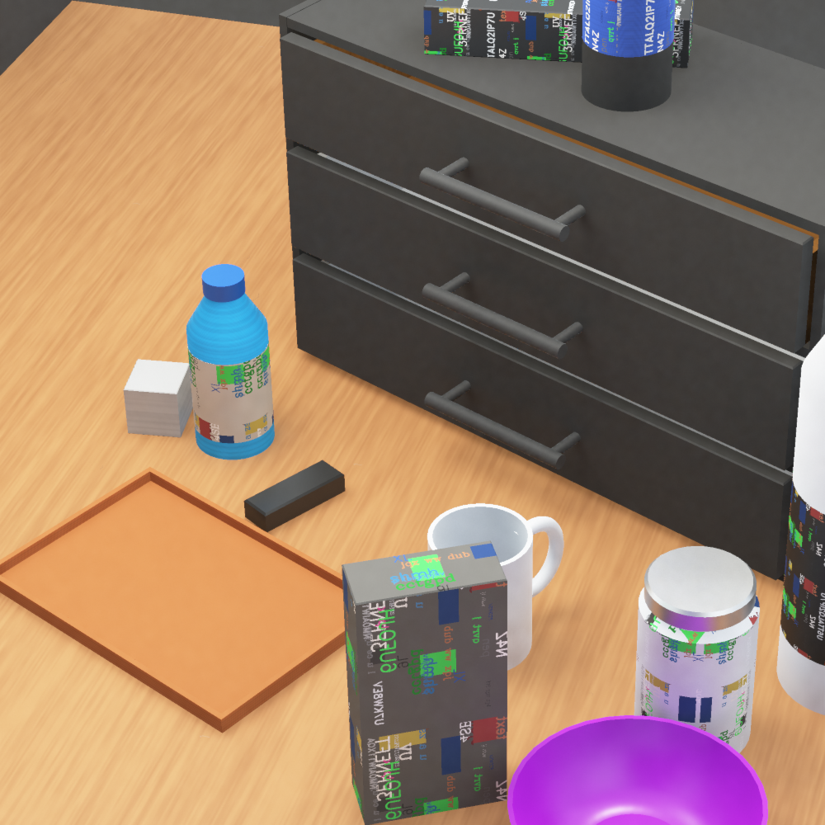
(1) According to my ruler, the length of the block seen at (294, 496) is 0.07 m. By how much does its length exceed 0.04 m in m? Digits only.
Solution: 0.03
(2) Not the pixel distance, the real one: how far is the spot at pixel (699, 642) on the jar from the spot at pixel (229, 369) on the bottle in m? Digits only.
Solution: 0.42
